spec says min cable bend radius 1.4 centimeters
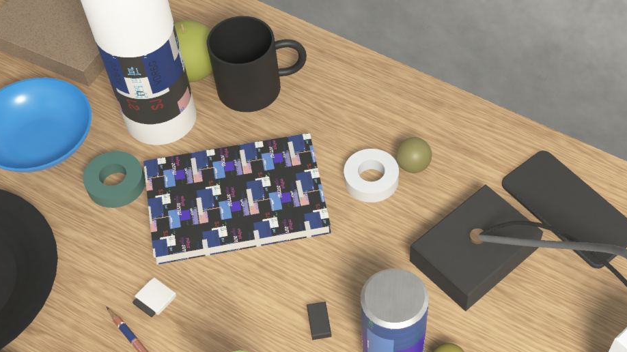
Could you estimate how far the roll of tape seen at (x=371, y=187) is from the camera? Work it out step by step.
Actual span ≈ 6.3 cm
Opposite edges: (344, 175), (398, 175)
Span in the image = 398 - 344 = 54 px
Focal length ≈ 940 px
Distance from the camera = focal length * actual span / span in the image = 940 * 6.3 / 54 = 109.7 cm
